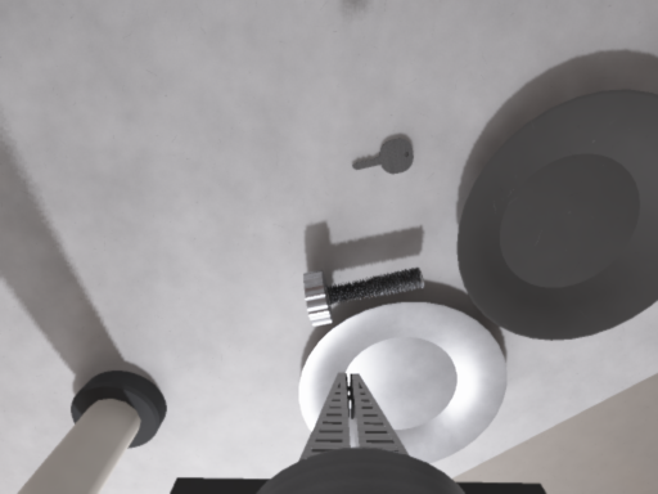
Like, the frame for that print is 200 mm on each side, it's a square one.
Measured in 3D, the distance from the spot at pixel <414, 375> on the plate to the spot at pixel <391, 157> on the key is 227 mm.
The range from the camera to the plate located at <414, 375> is 346 mm.
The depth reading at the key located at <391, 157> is 272 mm.
